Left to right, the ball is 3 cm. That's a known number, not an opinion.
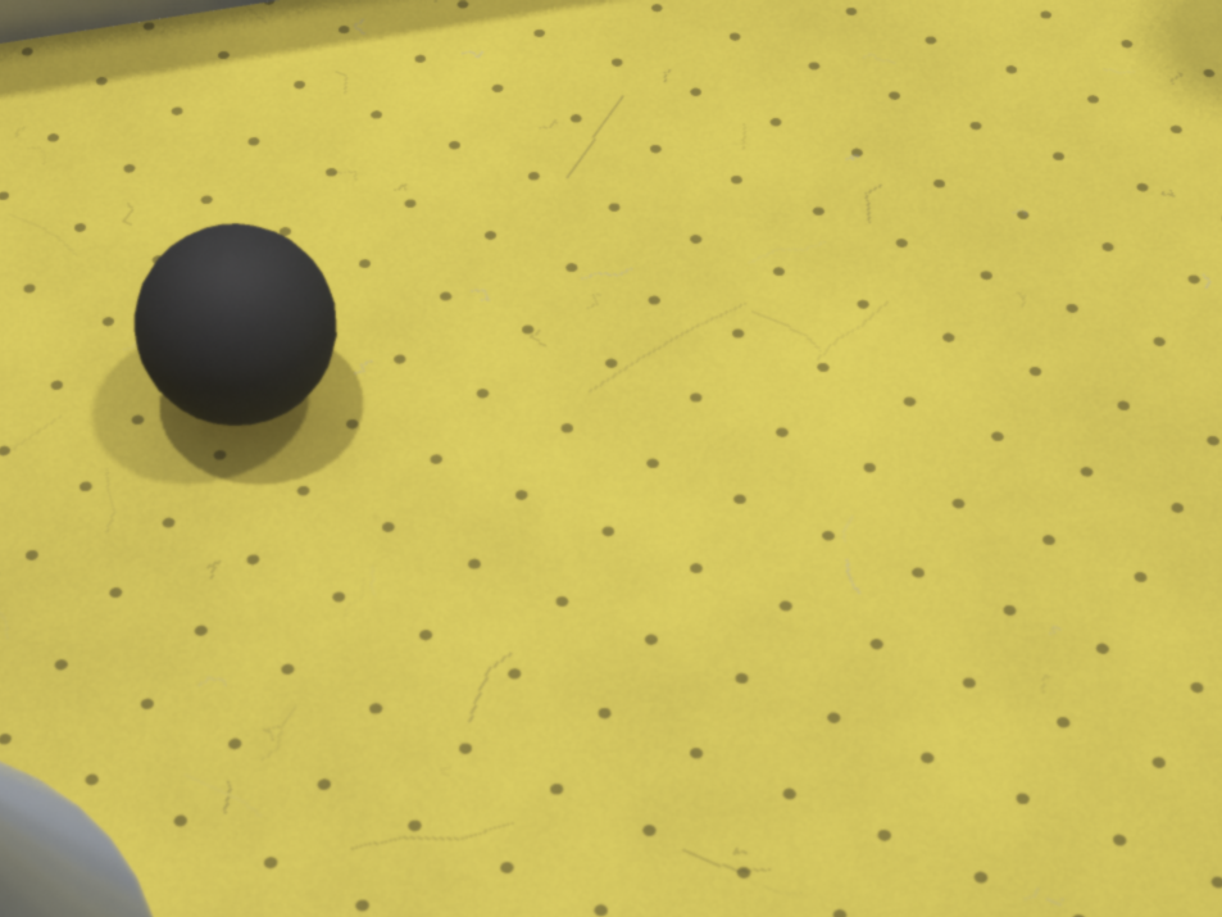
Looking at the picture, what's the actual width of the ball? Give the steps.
Actual size ≈ 3.0 cm (given)
So the width is 3.0 cm.
